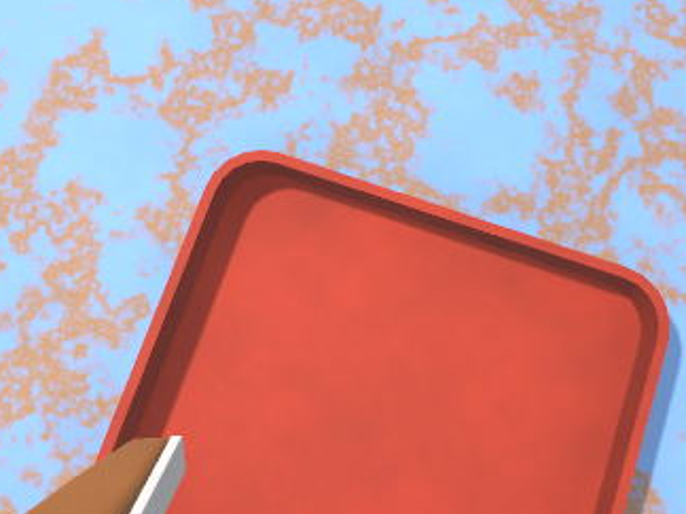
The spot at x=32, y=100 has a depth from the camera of 18 inches.
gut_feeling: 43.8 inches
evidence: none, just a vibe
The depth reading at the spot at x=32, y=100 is 18 inches.
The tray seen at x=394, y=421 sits 16.5 inches from the camera.
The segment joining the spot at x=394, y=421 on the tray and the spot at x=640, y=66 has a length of 8.8 inches.
